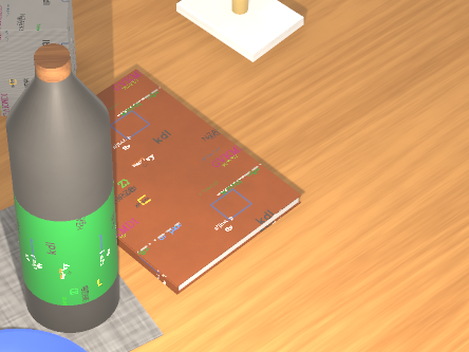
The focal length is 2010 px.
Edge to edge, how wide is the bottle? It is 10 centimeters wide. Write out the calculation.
True span = 10.0 cm (given)
Answer: 10.0 cm
